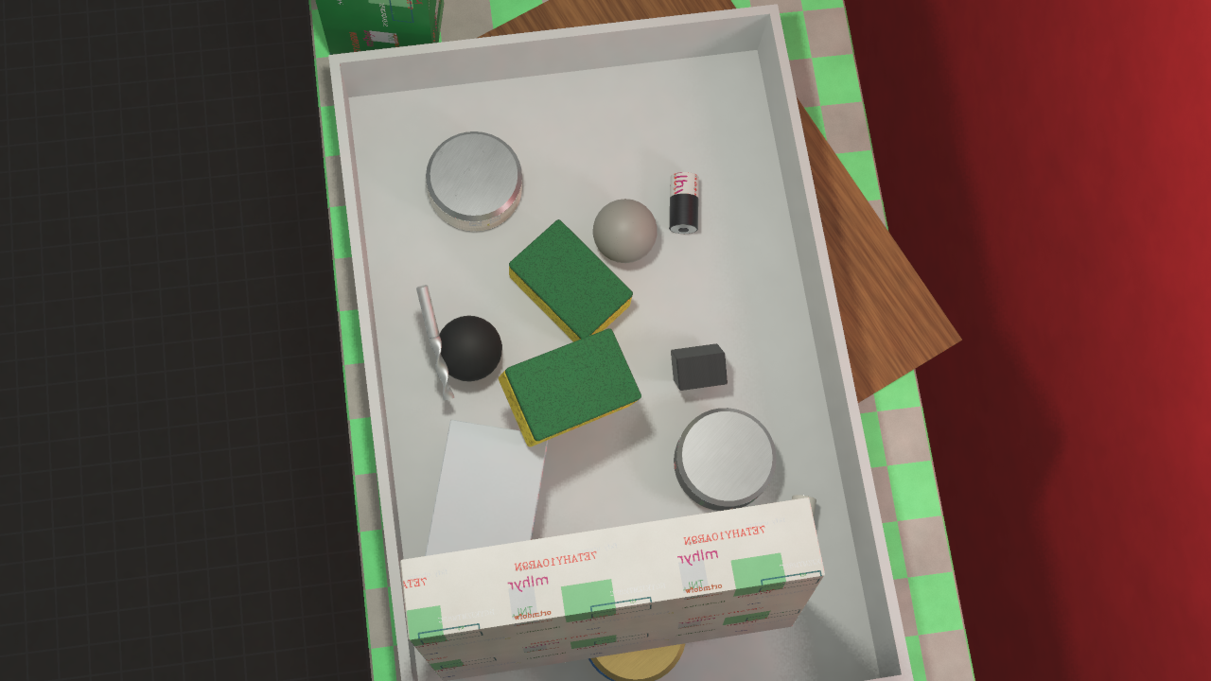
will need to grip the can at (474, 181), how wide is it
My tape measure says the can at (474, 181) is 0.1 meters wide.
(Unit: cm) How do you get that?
Physical size = 10.0 cm (as stated)
So the width is 10.0 cm.
